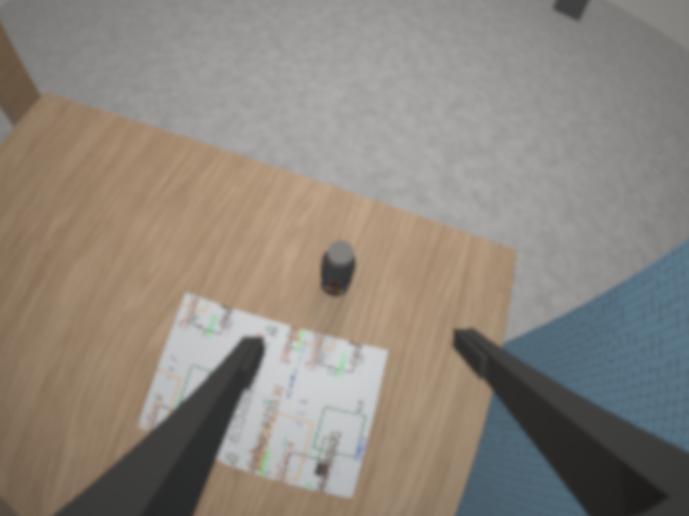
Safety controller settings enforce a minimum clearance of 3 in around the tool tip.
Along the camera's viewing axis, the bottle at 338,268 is 18 in out.
